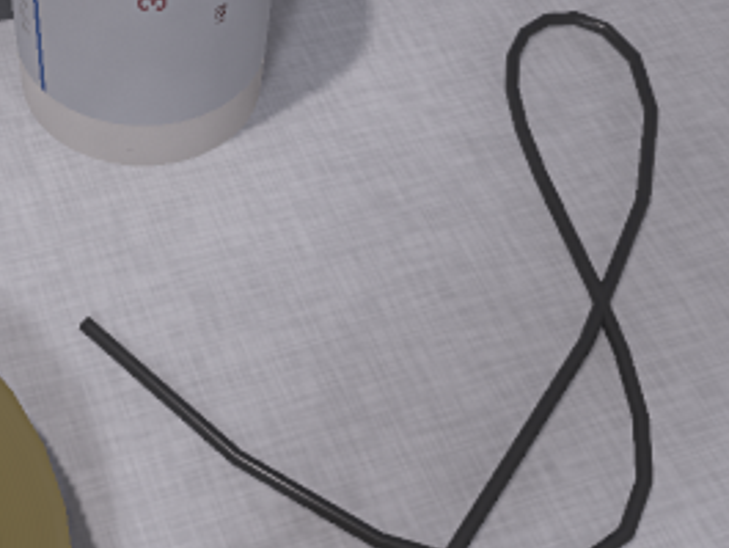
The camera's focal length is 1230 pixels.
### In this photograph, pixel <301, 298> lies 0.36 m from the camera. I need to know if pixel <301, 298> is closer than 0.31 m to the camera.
no

